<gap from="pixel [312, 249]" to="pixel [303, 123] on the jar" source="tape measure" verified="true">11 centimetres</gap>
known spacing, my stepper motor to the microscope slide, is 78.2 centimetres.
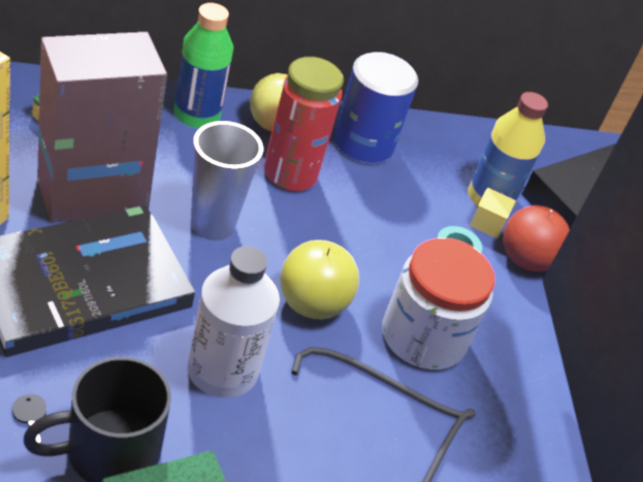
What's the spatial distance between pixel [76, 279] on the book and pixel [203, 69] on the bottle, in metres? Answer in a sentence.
The straight-line distance between pixel [76, 279] on the book and pixel [203, 69] on the bottle is 0.21 m.

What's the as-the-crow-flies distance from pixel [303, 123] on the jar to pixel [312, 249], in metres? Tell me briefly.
Straight-line distance, pixel [303, 123] on the jar to pixel [312, 249]: 0.11 m.

